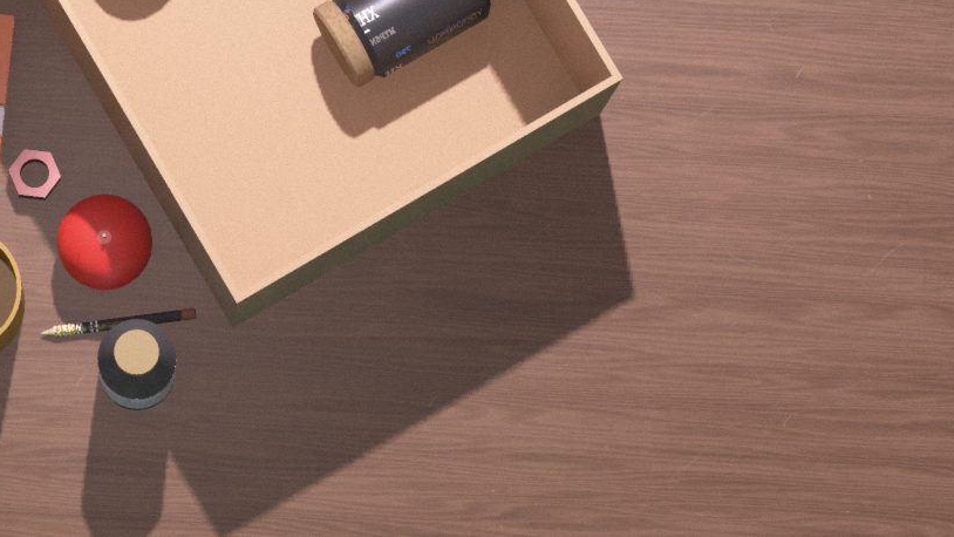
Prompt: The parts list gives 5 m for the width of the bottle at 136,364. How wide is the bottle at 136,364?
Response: That 5 m doesn't fit this picture. I'd estimate 5 centimeters.

